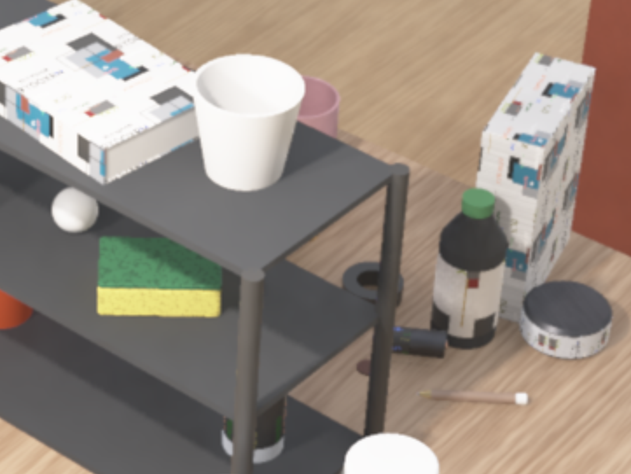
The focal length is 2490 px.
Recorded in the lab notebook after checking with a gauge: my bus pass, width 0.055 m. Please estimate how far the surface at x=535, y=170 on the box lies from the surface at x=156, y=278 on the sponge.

Roughly 0.4 m

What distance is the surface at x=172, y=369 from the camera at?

Roughly 2.06 m

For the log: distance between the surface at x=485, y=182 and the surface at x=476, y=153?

Roughly 1.48 m

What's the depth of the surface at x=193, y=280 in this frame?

Roughly 2.1 m

